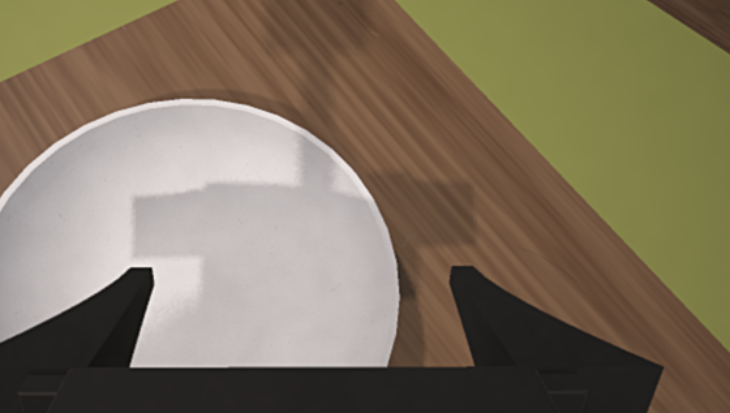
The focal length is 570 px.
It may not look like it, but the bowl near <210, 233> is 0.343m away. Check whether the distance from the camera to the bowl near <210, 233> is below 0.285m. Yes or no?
No
